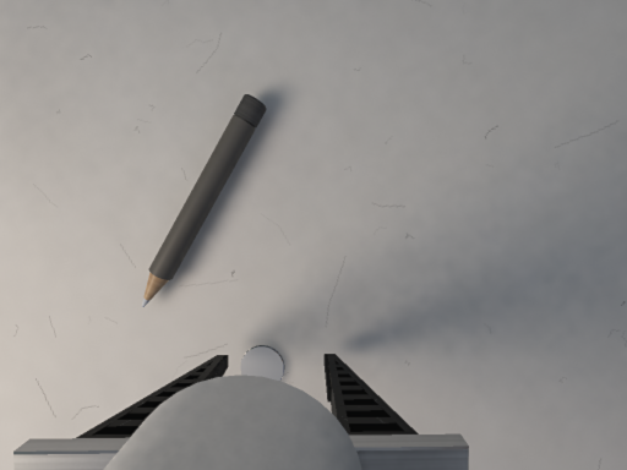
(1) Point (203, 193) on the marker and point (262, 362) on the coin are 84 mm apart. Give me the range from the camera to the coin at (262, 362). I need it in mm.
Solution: 158 mm.
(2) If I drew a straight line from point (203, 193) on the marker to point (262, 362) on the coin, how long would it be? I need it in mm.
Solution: 84 mm.
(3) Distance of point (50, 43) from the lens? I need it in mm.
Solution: 157 mm.
